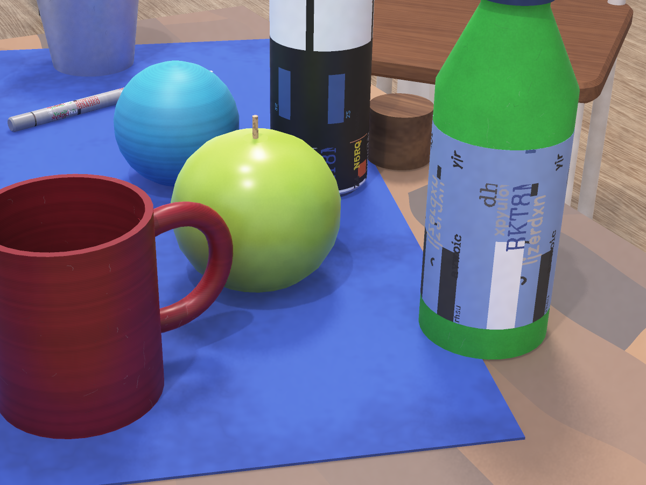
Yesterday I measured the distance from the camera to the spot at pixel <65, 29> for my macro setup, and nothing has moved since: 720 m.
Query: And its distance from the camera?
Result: Roughly 724 millimetres. The 720 m figure must have the wrong number or unit.
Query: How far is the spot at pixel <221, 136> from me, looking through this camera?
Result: around 487 millimetres
